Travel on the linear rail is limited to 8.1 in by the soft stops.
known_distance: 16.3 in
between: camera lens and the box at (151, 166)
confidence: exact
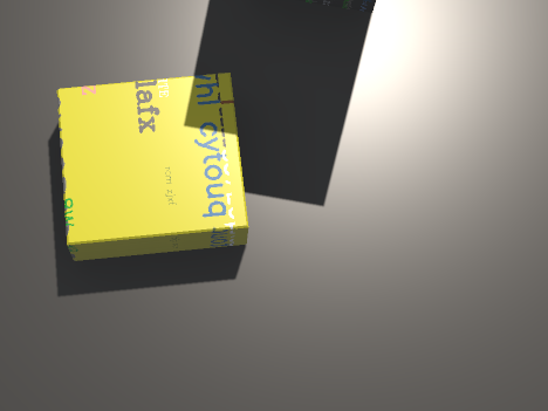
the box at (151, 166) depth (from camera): 16.3 in
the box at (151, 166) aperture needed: 2.5 in
